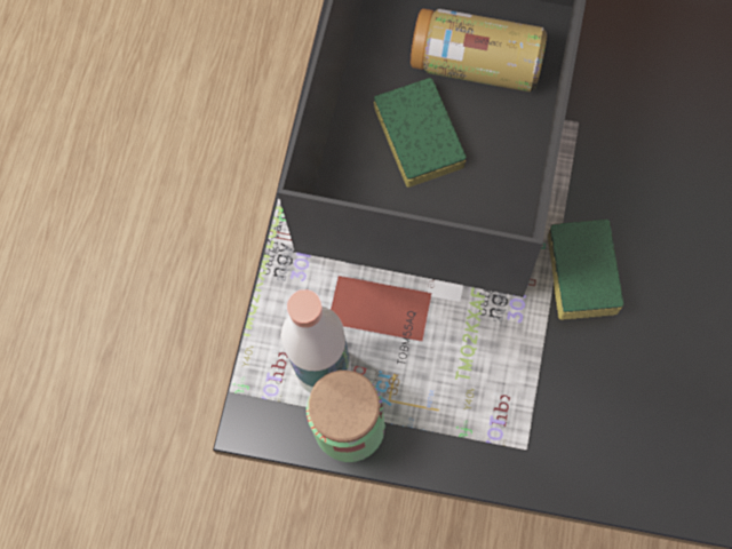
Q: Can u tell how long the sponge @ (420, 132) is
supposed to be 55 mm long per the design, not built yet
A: Approx. 116 mm
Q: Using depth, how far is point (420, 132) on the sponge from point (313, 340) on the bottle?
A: Approx. 334 mm
